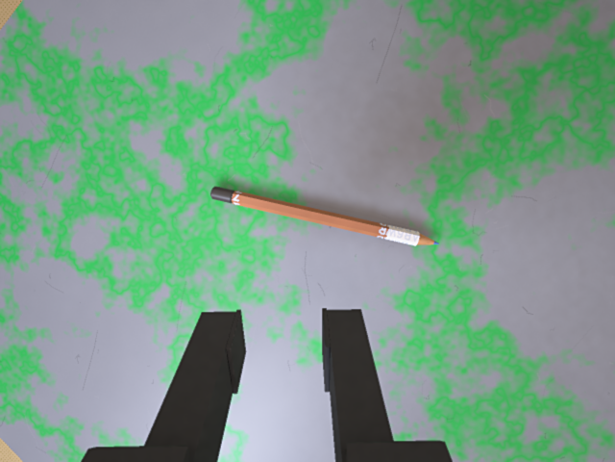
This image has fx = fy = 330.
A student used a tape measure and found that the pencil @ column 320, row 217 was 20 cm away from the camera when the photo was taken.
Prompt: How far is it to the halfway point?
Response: 10 cm

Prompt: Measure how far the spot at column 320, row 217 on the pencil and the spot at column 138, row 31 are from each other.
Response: approximately 16.6 cm

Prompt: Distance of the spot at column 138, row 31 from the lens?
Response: approximately 21.1 cm

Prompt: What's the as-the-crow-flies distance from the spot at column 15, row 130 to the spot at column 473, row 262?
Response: approximately 31.3 cm

